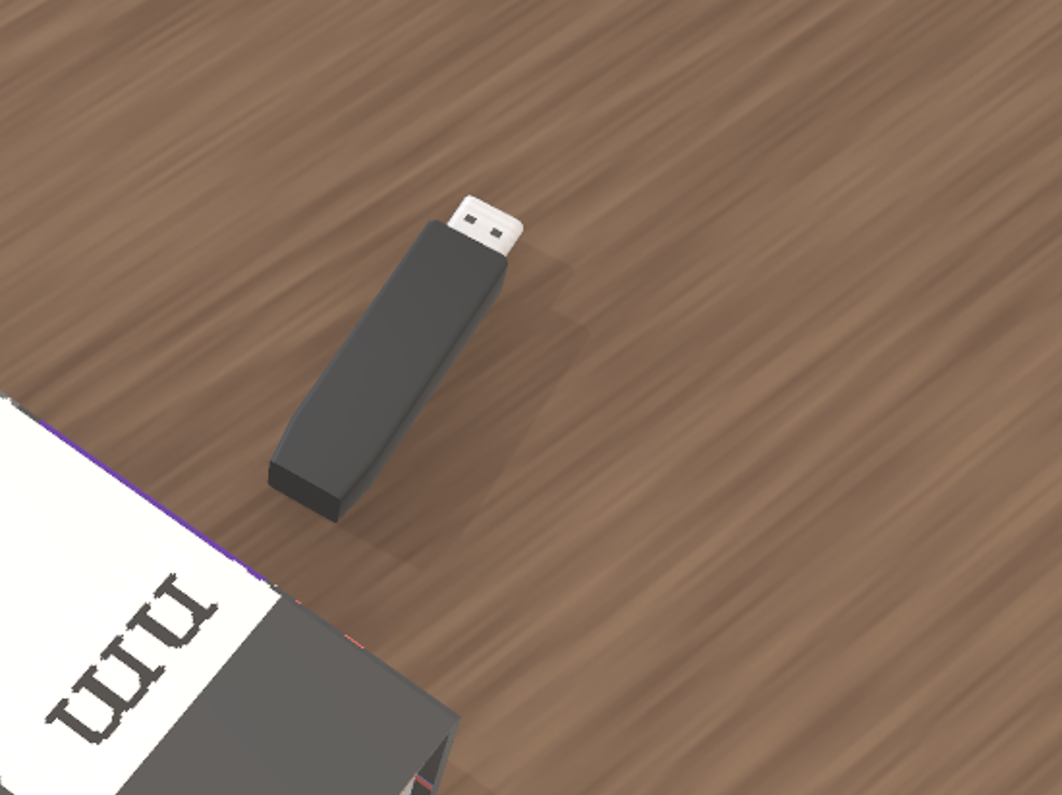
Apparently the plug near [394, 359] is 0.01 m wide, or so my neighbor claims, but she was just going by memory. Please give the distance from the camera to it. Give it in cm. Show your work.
Physical size ≈ 1.2 cm
Opposite edges: (356, 327), (439, 383)
Apparent size = √((439 − 356)² + (383 − 327)²) = 100 px
Focal length ≈ 2320 px
Depth = focal length × physical size ÷ apparent size = 2320 × 1.2 ÷ 100 = 27.8 cm
